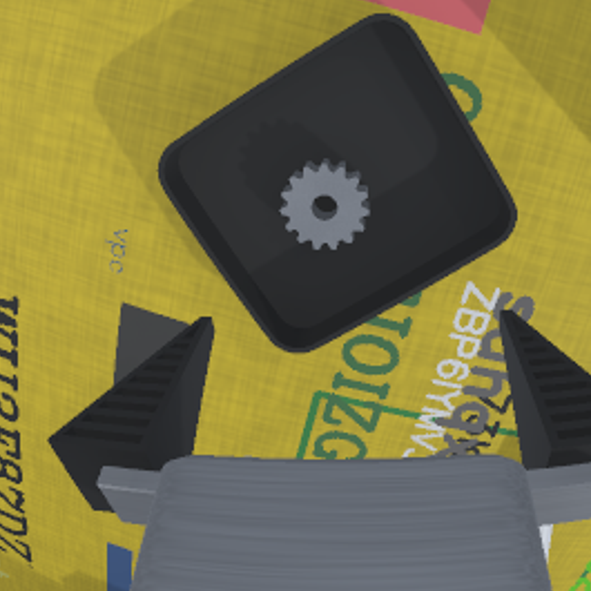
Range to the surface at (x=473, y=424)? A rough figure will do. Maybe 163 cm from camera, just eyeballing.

Around 26 cm.

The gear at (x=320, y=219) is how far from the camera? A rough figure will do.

About 22 cm from the camera.

